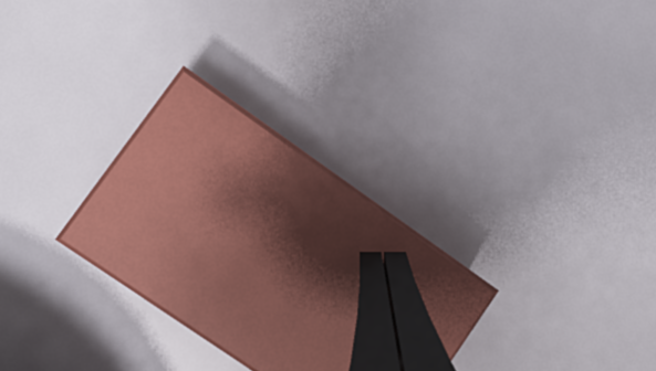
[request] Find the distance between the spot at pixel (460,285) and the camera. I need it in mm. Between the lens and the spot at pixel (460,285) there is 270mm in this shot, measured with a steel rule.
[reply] 270
